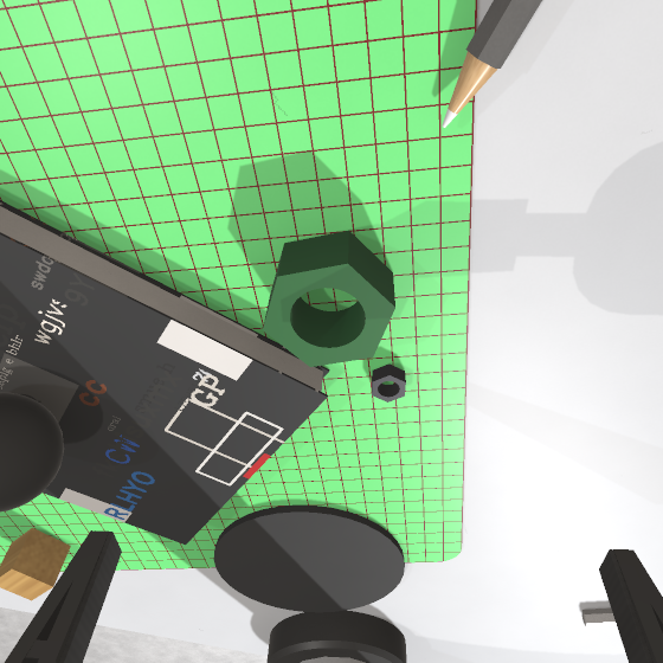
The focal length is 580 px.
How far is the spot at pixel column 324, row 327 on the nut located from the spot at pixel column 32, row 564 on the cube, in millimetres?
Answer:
218 millimetres
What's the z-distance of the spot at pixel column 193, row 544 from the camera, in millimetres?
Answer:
316 millimetres
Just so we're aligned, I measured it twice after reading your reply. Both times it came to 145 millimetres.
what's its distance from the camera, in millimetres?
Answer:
145 millimetres
